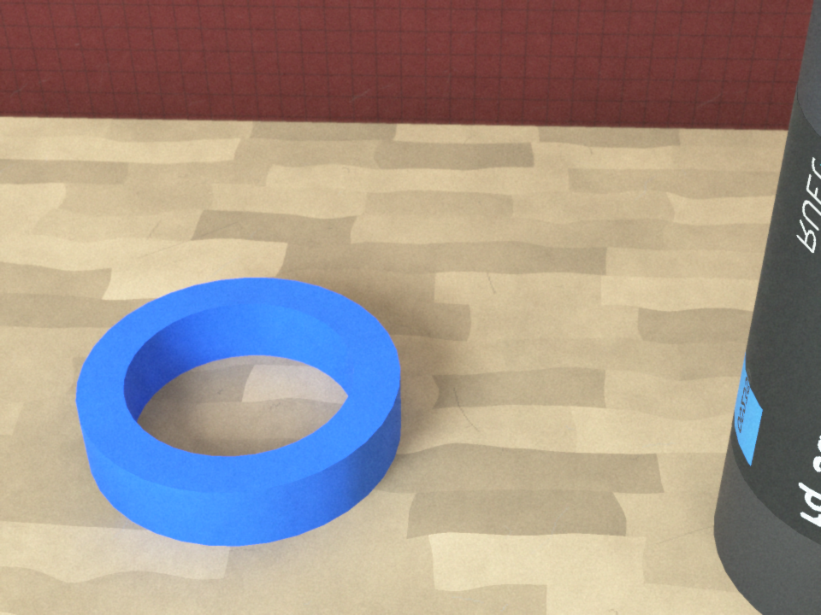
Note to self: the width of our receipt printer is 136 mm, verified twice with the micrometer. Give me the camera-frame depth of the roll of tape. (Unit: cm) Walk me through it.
Physical span ≈ 10.4 cm
Opposite edges: (78, 411), (400, 411)
Span in the image = 400 - 78 = 322 px
Focal length ≈ 1340 px
Depth = focal length × physical span / span in the image = 1340 × 10.4 / 322 = 43.3 cm
